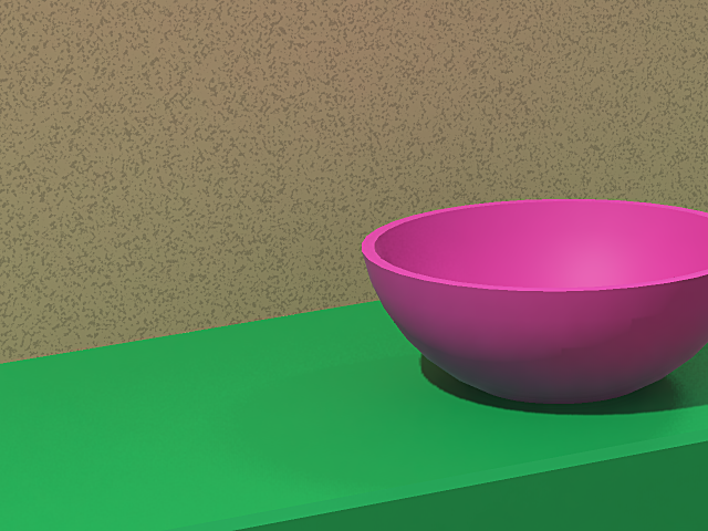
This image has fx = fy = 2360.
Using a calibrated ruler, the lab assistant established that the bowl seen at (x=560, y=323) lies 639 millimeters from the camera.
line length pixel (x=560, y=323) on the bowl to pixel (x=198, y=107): 165 millimeters
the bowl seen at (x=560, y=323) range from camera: 639 millimeters
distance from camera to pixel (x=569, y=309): 637 millimeters
